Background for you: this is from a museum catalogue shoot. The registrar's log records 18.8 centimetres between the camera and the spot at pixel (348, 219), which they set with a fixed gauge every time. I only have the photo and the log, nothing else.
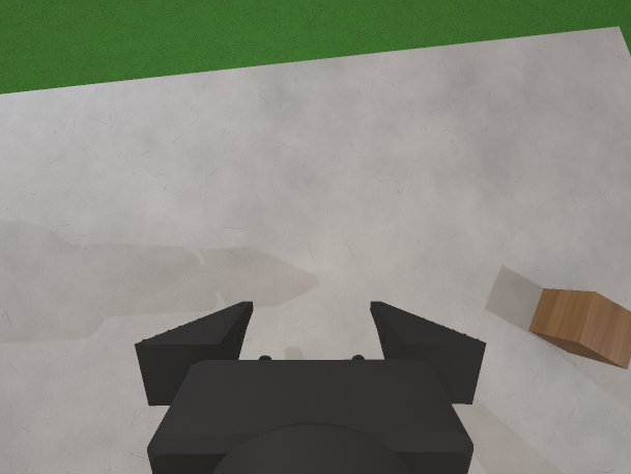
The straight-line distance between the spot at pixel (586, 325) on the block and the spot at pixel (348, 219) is 15.6 centimetres.
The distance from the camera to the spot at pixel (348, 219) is 18.8 centimetres.
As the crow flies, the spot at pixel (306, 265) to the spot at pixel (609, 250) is 23.7 centimetres.
